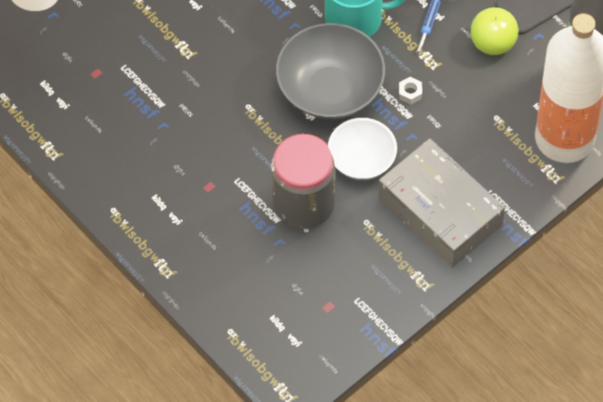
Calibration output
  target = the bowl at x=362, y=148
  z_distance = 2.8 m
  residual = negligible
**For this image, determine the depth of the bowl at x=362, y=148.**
2.8 m.

